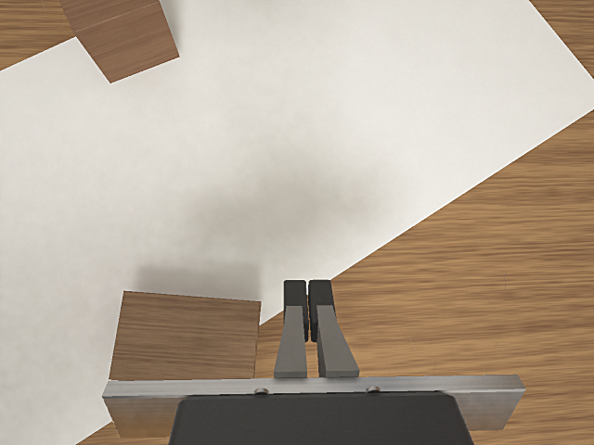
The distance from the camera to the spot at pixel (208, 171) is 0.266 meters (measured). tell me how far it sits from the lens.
0.266 meters

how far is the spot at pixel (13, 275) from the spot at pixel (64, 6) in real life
0.169 meters

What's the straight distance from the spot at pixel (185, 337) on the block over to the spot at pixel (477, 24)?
0.321 meters

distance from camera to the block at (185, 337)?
0.218 meters

